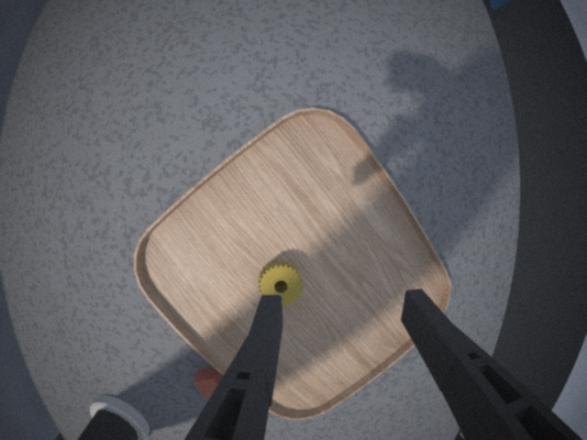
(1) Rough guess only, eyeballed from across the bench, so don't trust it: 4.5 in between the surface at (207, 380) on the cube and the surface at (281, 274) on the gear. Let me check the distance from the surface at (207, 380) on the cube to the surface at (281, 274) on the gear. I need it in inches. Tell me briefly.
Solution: Around 5.5 in, point to point.
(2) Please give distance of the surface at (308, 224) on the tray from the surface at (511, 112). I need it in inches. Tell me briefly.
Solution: Straight line: 14.1 in.
